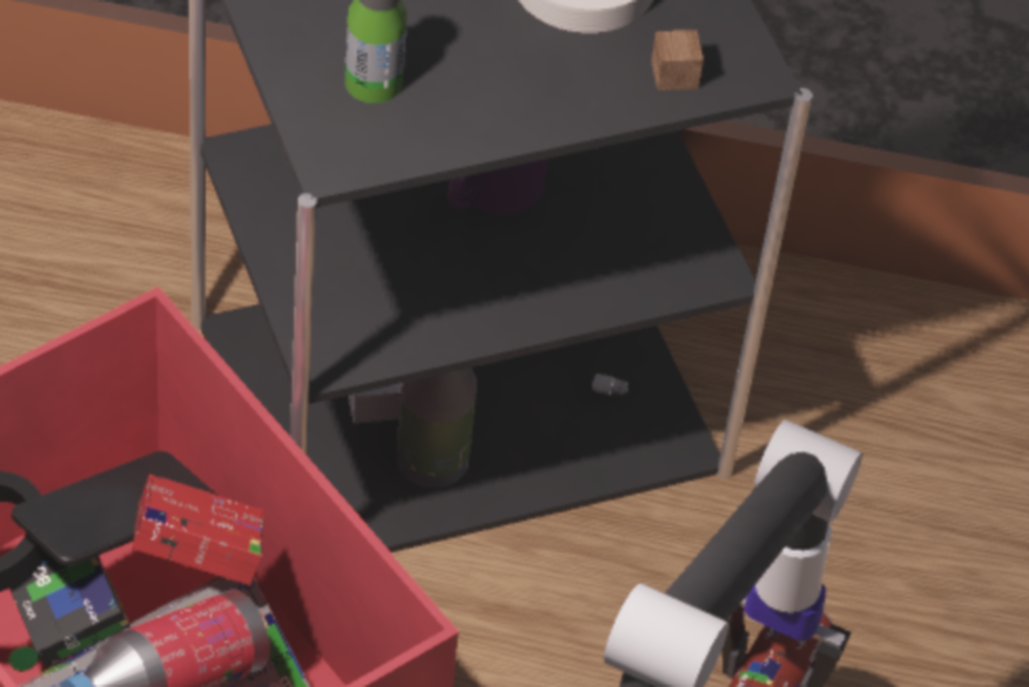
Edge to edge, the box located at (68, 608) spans 0.07 m.
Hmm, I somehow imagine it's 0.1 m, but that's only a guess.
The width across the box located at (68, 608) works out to 0.07 m.
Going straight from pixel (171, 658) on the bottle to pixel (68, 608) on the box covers 0.14 m.
